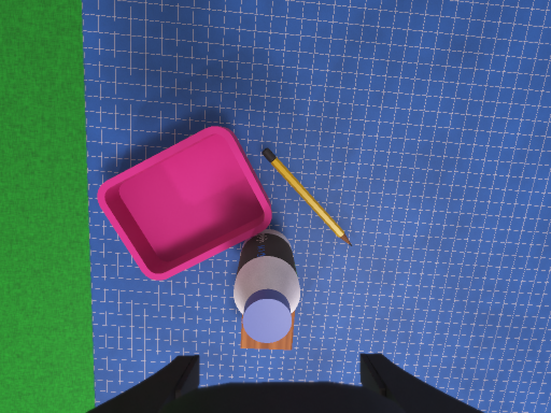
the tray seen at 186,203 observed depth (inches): 12.3
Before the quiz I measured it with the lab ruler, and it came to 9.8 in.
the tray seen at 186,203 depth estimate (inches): 9.8
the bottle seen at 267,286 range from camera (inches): 7.1
